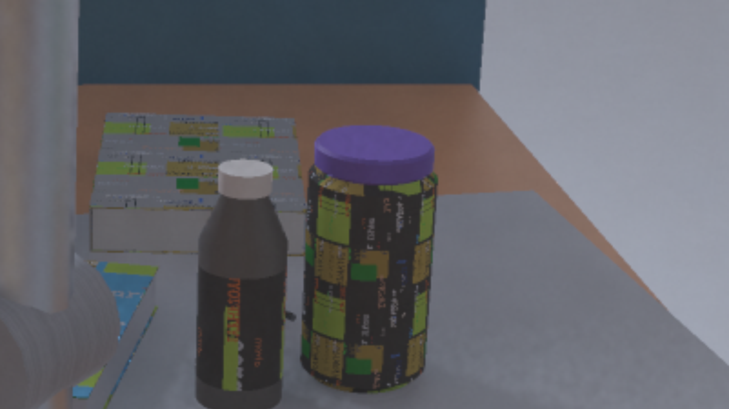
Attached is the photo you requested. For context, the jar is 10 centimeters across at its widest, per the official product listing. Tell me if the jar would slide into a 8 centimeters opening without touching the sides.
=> No.
